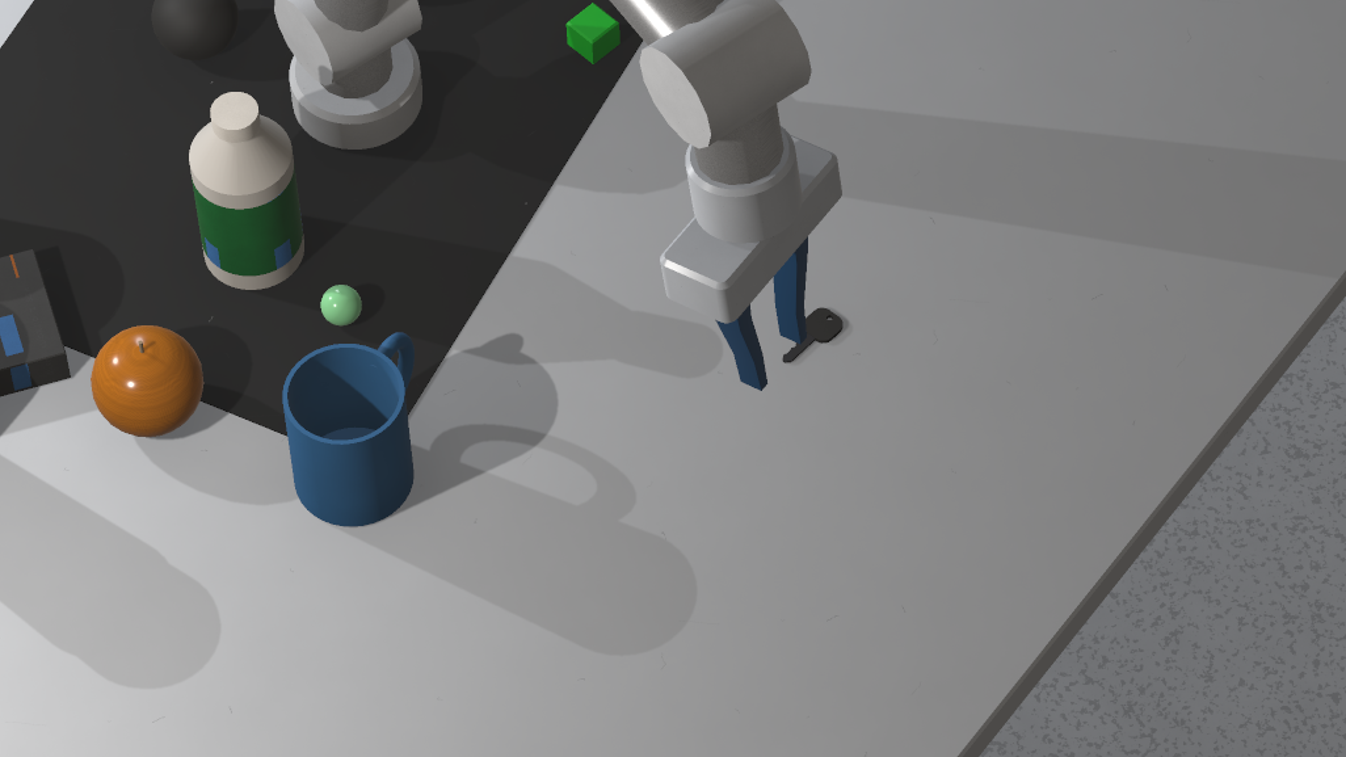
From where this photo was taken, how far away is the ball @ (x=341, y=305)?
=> 3.64 meters
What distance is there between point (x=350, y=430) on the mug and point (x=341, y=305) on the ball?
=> 0.09 meters
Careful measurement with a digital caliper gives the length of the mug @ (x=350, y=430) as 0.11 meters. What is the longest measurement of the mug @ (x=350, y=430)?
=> 0.11 meters
